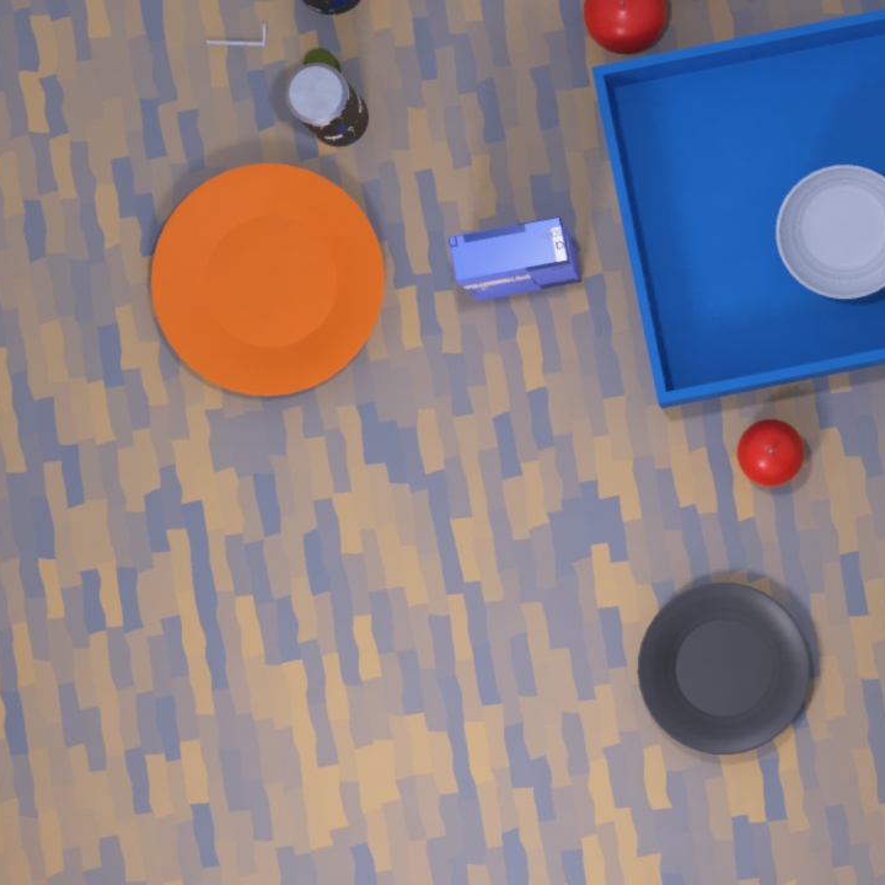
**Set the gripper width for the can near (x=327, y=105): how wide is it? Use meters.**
0.05 m

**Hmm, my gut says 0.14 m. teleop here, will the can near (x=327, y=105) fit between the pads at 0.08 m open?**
Yes

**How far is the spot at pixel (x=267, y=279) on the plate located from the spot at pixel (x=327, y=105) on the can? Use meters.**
0.2 m

